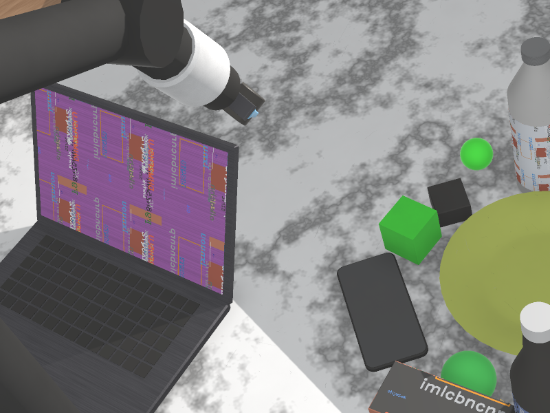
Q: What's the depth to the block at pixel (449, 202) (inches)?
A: 48.8 inches
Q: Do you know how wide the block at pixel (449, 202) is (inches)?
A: 1.7 inches
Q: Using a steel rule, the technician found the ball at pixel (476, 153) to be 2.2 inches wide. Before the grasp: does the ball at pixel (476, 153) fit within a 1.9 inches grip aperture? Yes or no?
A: No
